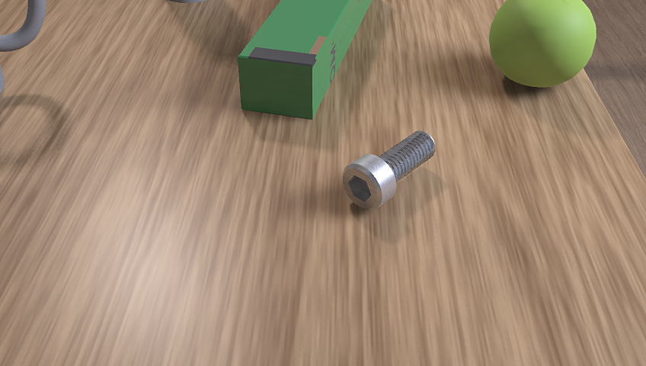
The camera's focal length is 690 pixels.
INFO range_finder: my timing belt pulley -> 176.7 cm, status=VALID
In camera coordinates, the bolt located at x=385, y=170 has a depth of 32.4 cm.
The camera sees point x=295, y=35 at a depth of 40.7 cm.
